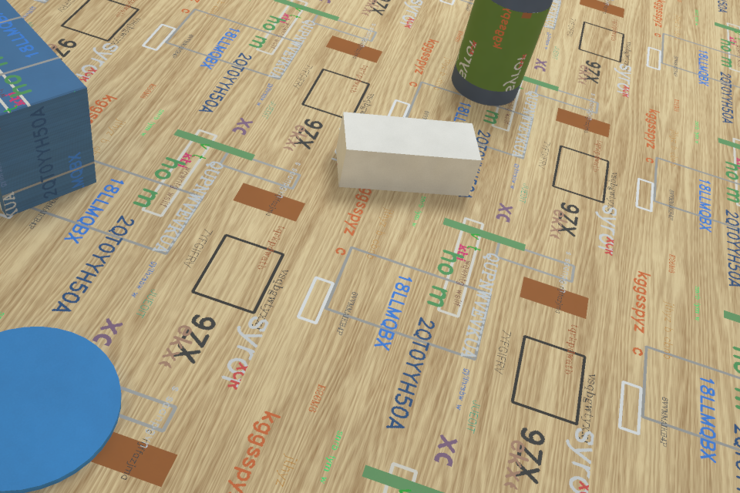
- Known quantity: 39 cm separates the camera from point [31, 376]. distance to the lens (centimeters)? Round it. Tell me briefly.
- The distance from the camera to point [31, 376] is 39 cm.
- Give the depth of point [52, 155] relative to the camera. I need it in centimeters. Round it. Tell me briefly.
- Along the camera's viewing axis, point [52, 155] is 45 cm out.
